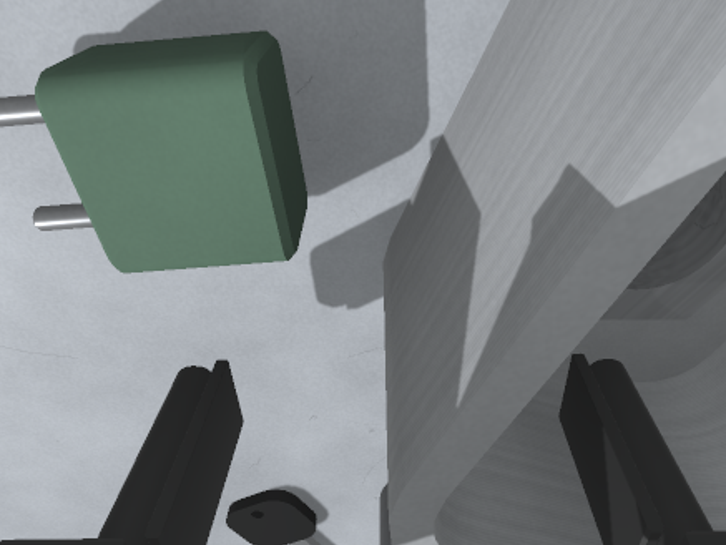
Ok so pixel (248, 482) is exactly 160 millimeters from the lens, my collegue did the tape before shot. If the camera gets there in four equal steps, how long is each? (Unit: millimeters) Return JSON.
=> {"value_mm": 40}
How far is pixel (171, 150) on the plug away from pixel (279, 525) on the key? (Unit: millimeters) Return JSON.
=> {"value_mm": 135}
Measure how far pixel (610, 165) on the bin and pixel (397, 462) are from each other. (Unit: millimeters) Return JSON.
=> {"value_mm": 44}
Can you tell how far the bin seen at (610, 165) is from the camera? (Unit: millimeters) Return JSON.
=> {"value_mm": 42}
